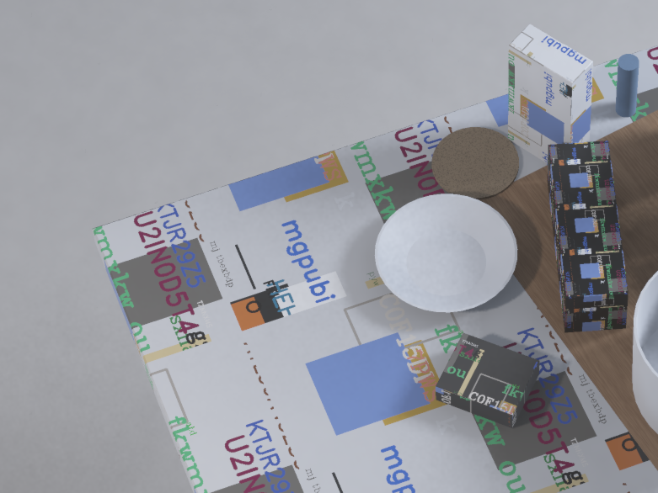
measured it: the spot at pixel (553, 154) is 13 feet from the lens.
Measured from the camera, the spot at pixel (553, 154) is 13 feet away.
